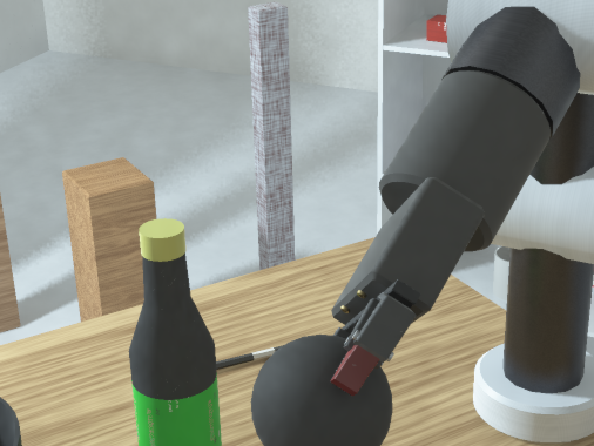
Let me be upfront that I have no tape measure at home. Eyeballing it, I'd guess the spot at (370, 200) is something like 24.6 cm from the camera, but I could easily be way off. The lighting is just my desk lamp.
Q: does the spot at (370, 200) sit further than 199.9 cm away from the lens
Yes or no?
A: yes
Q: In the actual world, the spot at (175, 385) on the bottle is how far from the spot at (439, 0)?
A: 160.9 cm
